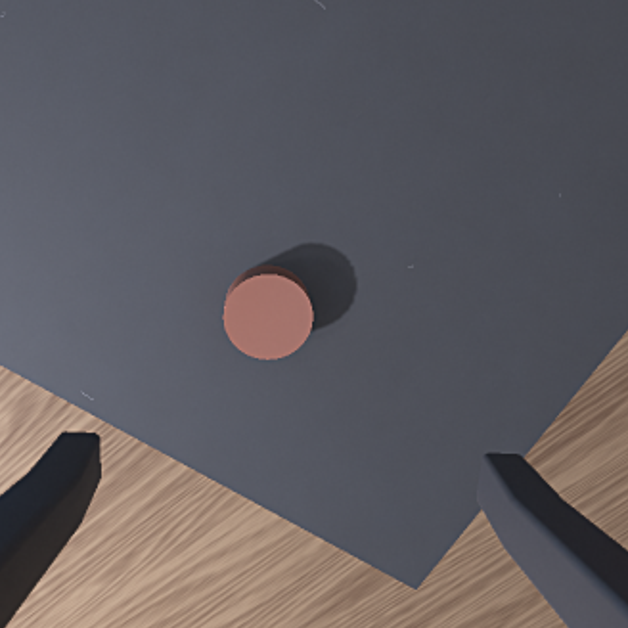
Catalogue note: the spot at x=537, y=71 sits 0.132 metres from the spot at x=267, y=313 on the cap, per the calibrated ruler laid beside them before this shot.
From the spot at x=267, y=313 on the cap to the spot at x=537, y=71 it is 0.132 metres.
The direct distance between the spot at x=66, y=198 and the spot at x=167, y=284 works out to 0.051 metres.
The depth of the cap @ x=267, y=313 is 0.251 metres.
